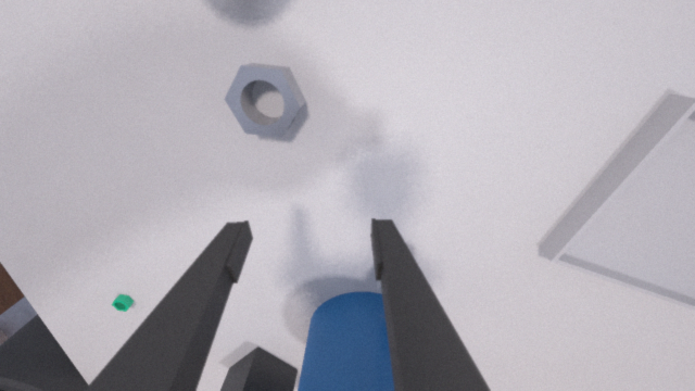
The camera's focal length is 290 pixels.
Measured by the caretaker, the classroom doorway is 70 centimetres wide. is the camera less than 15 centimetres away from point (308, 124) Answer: yes
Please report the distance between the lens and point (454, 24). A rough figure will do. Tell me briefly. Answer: Along the camera's viewing axis, point (454, 24) is 11 centimetres out.
